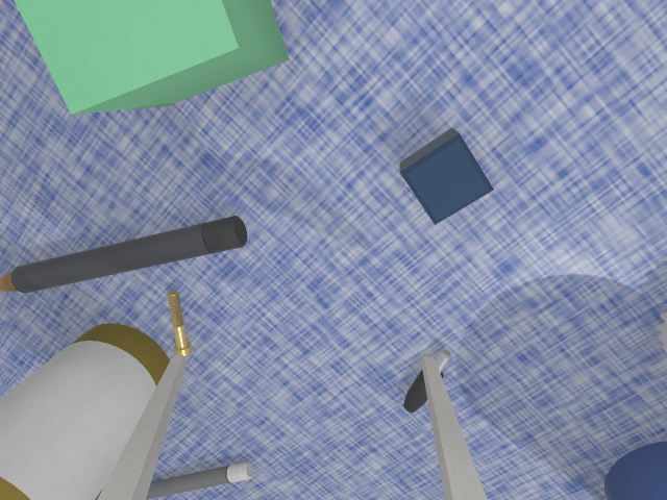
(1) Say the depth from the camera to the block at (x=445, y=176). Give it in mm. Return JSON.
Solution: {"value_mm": 133}
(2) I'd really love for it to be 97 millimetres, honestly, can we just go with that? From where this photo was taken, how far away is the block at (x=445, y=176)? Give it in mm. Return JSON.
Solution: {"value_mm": 133}
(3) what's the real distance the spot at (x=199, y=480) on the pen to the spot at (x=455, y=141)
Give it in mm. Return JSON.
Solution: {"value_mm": 214}
